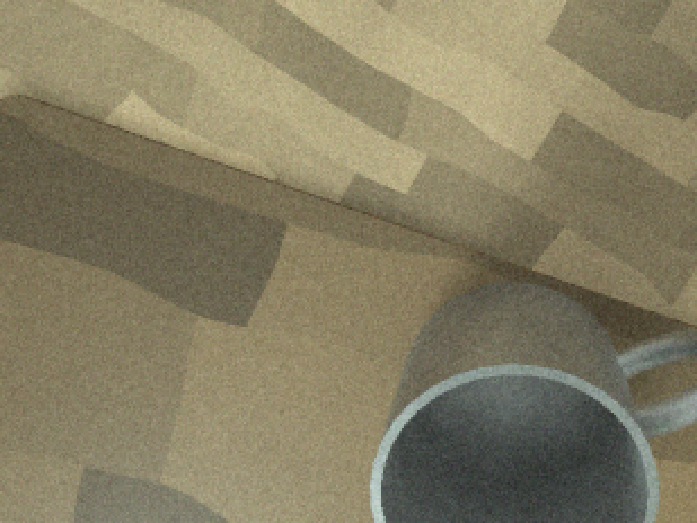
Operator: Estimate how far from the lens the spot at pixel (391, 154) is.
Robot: 30.3cm
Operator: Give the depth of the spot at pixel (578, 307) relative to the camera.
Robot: 29.3cm
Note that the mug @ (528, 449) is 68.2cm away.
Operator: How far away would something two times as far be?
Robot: 136.4cm
